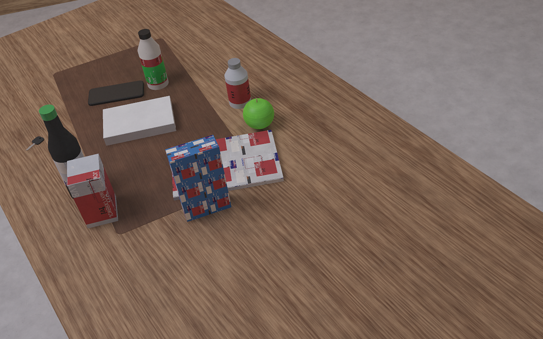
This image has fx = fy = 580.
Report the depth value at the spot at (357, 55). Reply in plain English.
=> Along the camera's viewing axis, the spot at (357, 55) is 280.7 cm out.
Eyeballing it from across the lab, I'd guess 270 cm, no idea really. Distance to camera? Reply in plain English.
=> The camera is separated from the spot at (357, 55) by 280.7 cm.
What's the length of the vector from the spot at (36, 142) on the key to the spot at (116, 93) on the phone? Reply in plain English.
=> The vector from the spot at (36, 142) on the key to the spot at (116, 93) on the phone has a length of 24 cm.
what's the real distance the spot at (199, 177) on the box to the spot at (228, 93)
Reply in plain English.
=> The segment joining the spot at (199, 177) on the box and the spot at (228, 93) has a length of 37.2 cm.
